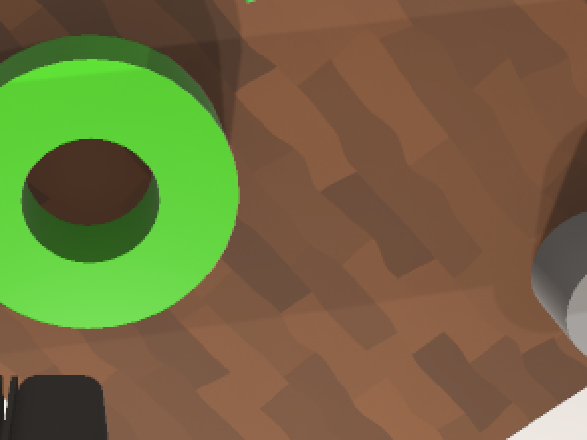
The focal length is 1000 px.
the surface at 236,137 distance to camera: 24.7 cm
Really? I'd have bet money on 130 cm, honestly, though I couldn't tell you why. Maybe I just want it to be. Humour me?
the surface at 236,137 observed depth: 24.7 cm
